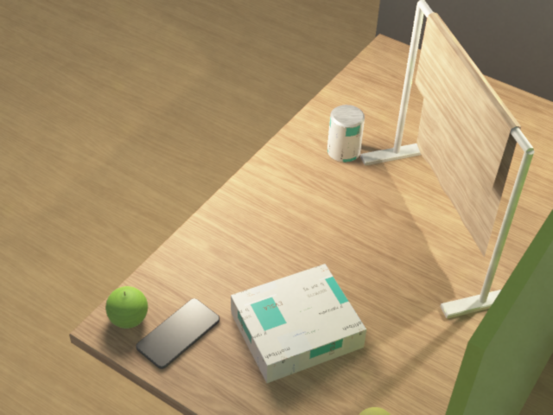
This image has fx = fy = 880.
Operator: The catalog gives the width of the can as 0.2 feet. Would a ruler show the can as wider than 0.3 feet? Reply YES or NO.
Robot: NO
